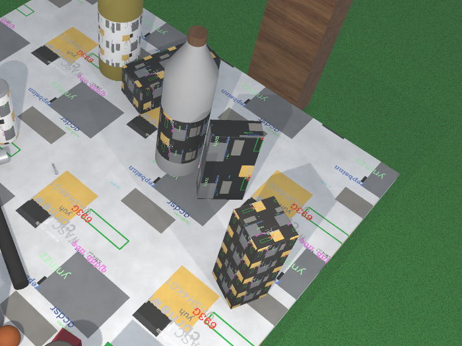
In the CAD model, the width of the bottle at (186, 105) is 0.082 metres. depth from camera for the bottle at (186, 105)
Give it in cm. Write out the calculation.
True size = 8.2 cm (from the question)
Opposite edges: (162, 98), (211, 103)
Apparent size = √((211 - 162)² + (103 - 98)²) = 49 px
Focal length ≈ 570 px
Depth = focal length · true size / apparent size = 570 · 8.2 / 49 = 95.4 cm
